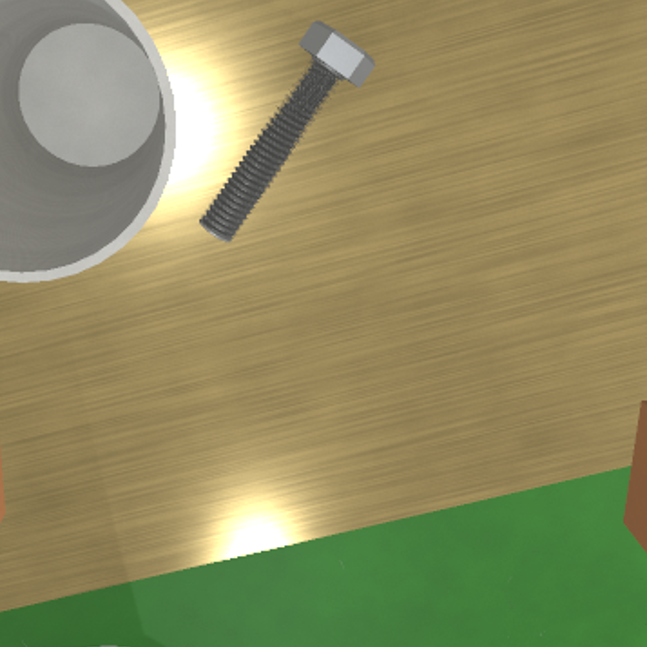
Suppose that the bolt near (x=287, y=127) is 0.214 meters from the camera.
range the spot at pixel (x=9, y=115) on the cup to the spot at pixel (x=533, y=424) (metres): 0.189
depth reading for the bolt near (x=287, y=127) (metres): 0.214
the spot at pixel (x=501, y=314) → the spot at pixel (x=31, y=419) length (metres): 0.154
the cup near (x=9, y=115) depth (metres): 0.209
